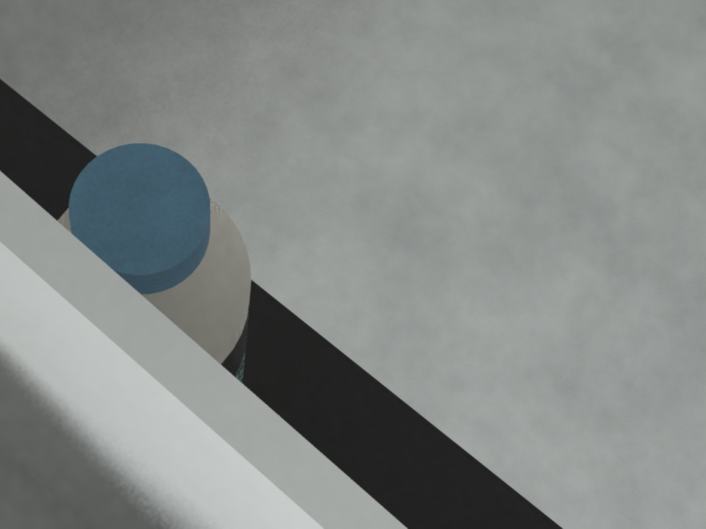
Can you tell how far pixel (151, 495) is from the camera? 41.6 cm
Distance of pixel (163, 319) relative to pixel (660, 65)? 114.4 cm
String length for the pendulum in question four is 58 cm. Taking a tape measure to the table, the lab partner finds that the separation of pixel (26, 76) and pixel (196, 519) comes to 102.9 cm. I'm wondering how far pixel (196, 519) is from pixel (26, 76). 102.9 cm
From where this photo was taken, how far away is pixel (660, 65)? 143 cm
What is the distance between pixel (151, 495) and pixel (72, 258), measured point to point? 10.1 cm
